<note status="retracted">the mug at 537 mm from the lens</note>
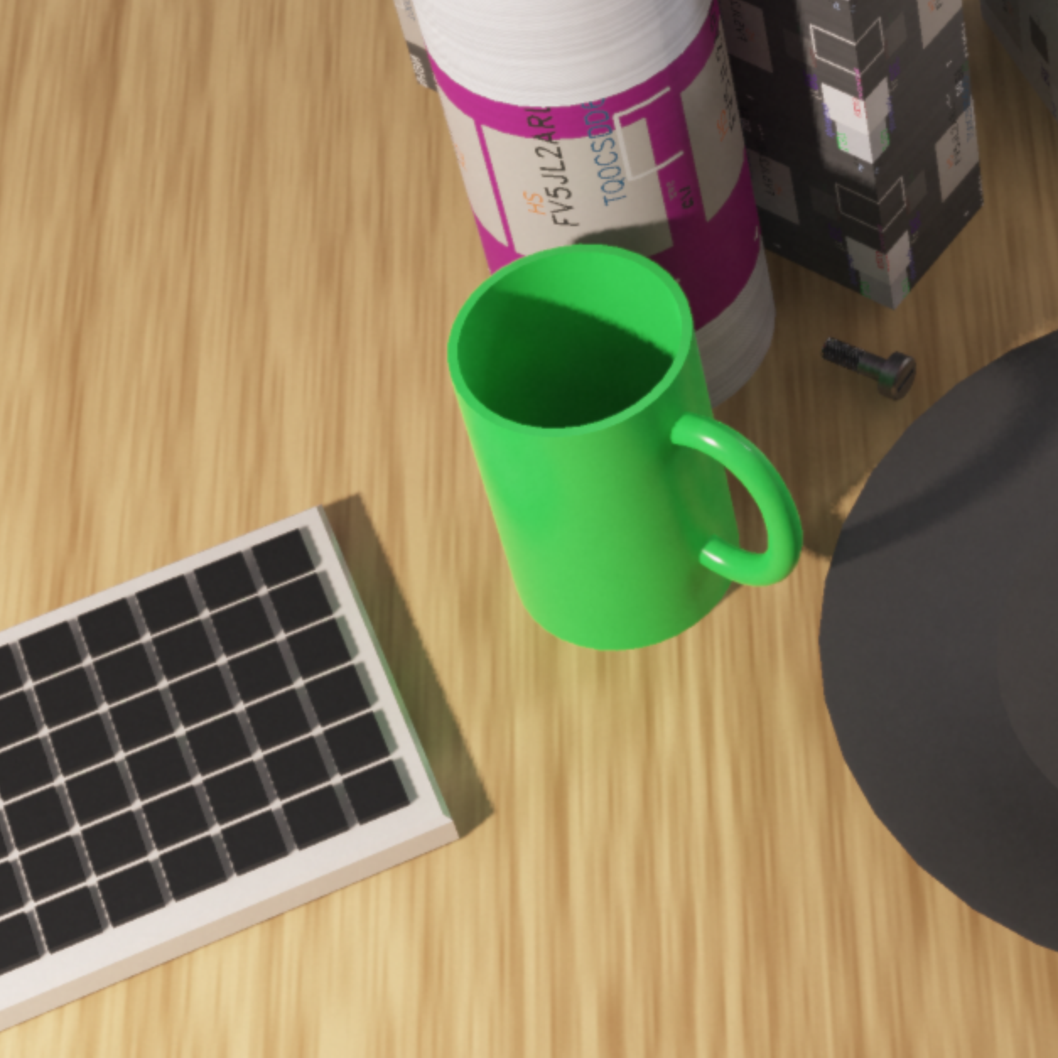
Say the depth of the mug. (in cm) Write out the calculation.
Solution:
True size ~ 12.7 cm
Opposite edges: (510, 265), (695, 623)
Size in pixels = sqrt((695 - 510)**2 + (623 - 265)**2) = 403 px
Focal length ~ 3430 px
Distance = focal length * true size / size in pixels = 3430 * 12.7 / 403 = 108.1 cm
